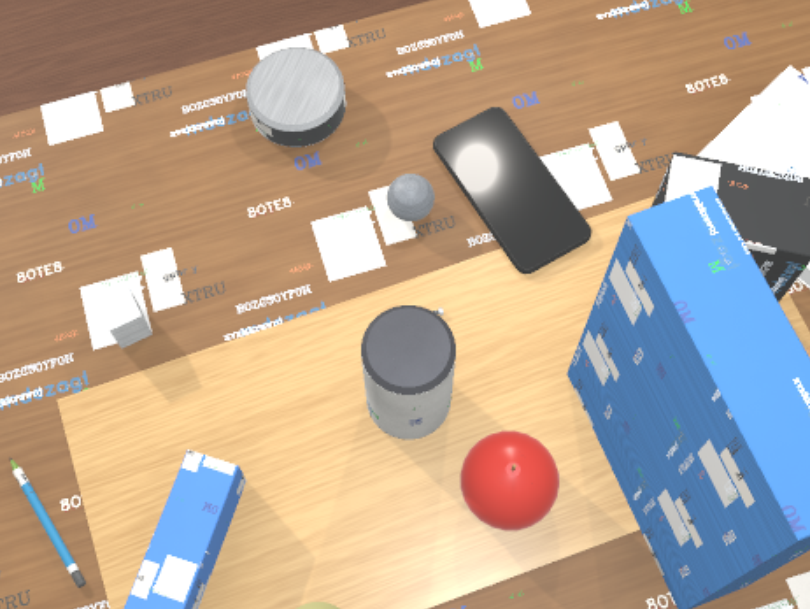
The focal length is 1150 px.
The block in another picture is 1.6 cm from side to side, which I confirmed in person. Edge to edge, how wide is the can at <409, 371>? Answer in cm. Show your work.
Distance from the camera ≈ 79.2 cm
Endpoints: (363, 372), (453, 372)
Size in pixels = 453 - 363 = 90 px
True size = distance from the camera · size in pixels / focal length = 79.2 · 90 / 1150 = 6.2 cm
